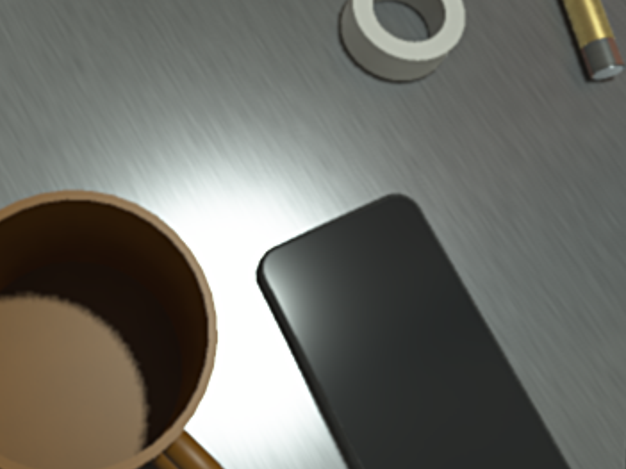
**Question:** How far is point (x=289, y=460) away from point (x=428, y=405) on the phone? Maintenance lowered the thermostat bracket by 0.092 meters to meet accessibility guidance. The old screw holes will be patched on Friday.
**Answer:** Around 0.055 meters, point to point.

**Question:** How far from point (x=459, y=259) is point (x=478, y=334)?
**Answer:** About 0.033 meters apart.

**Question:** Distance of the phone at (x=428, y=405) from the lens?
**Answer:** The camera is 0.352 meters from the phone at (x=428, y=405).

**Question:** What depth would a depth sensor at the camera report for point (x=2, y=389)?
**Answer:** That's 0.319 meters.

